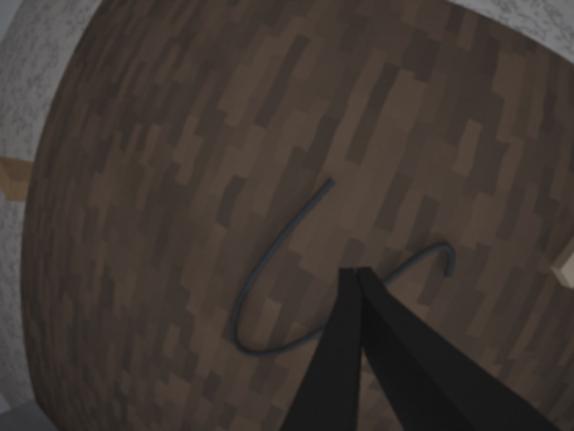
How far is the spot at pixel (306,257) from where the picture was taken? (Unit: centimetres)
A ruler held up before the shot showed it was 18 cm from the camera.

18 cm

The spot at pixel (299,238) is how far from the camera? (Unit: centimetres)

18.1 cm

